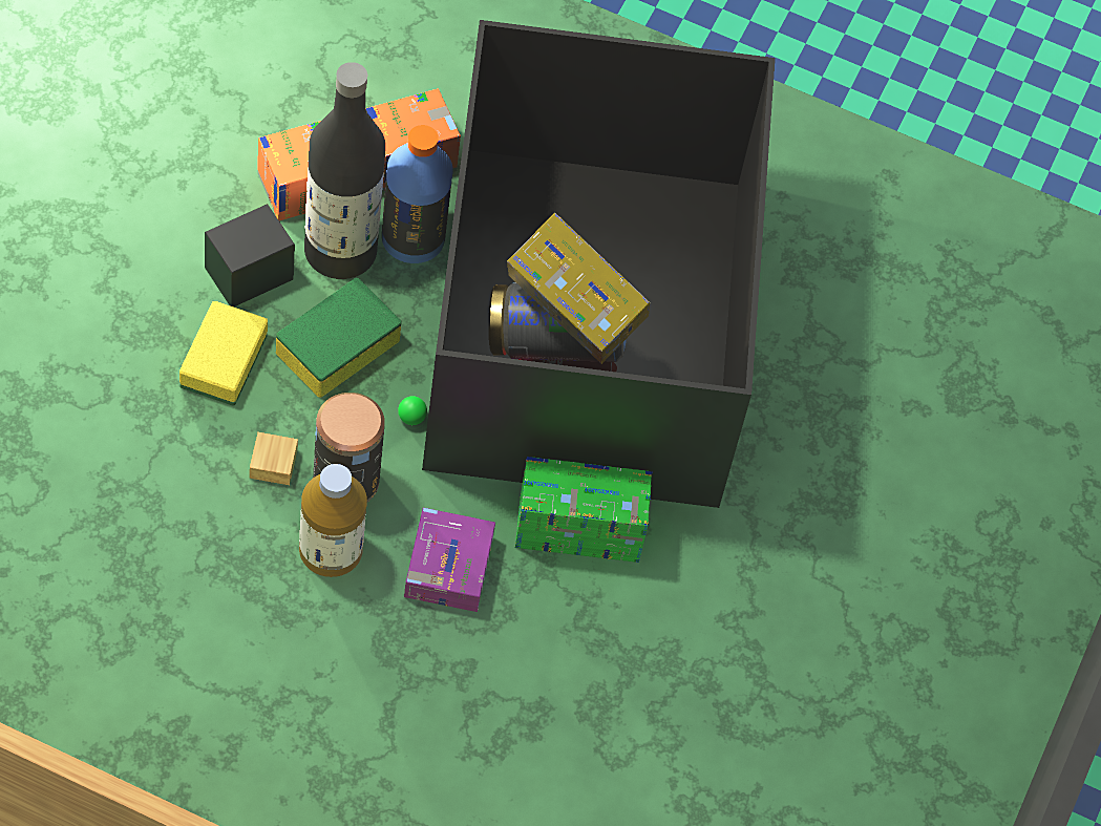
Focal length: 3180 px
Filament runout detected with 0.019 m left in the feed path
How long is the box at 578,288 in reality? approximately 0.13 m
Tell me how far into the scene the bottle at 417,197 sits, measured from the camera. approximately 3.21 m
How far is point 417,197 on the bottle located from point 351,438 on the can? approximately 0.29 m
